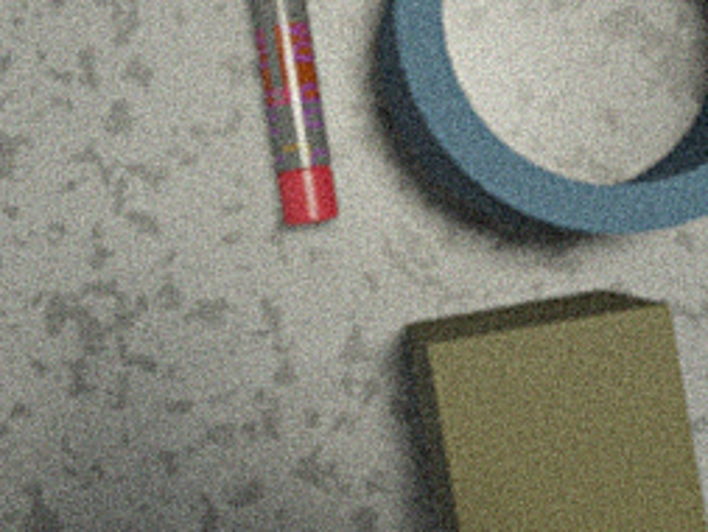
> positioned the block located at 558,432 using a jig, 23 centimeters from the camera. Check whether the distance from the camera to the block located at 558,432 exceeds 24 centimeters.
no
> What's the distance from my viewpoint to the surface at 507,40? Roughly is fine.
28 centimeters
